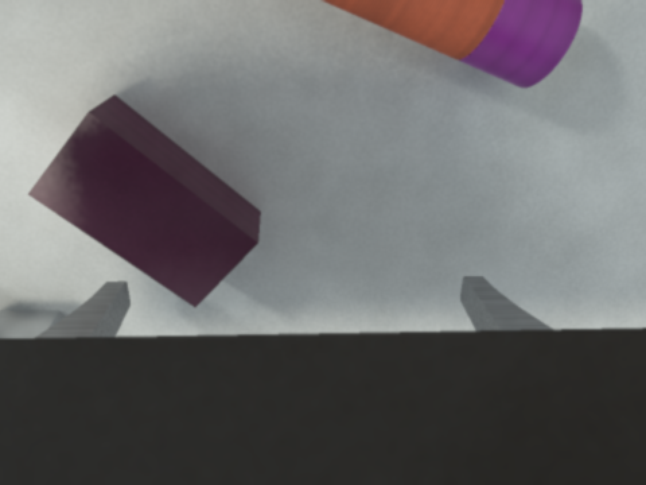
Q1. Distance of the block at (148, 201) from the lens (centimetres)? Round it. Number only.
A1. 10

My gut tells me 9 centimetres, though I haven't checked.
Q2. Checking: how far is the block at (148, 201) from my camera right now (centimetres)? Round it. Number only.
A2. 10

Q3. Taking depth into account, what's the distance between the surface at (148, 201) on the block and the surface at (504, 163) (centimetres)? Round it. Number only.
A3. 8

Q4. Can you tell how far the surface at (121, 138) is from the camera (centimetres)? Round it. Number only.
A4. 9

